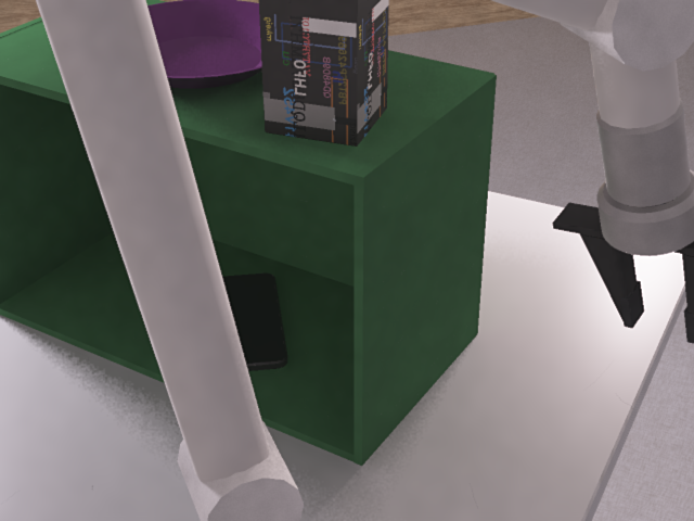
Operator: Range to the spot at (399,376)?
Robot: about 34.2 in
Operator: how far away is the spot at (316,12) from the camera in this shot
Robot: about 28.4 in
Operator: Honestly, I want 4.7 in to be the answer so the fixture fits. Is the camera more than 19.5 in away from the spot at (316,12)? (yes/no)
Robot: yes
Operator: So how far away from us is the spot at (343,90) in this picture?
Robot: about 29.3 in
